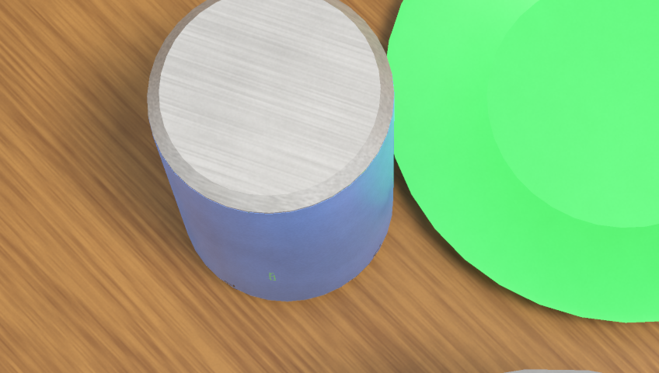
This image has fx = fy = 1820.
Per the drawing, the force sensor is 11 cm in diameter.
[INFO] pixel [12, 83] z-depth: 66.1 cm.
